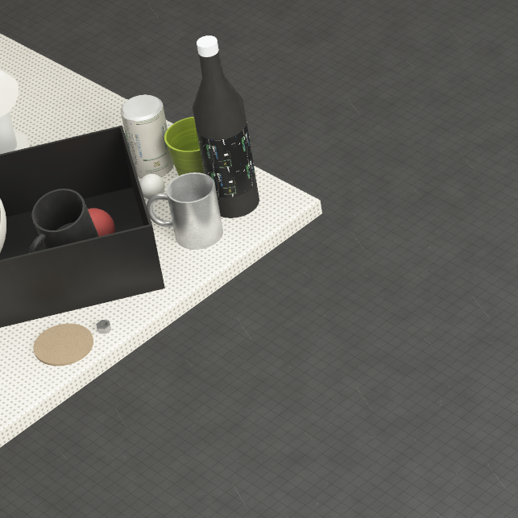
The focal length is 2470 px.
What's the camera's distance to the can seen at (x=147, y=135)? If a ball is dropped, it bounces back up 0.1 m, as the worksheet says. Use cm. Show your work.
Real size ≈ 12.4 cm
Edge pixels: (139, 96), (154, 173)
Size in the image = √((154 − 139)² + (173 − 96)²) = 78 px
Depth = focal length × real size / size in the image = 2470 × 12.4 / 78 = 392.7 cm
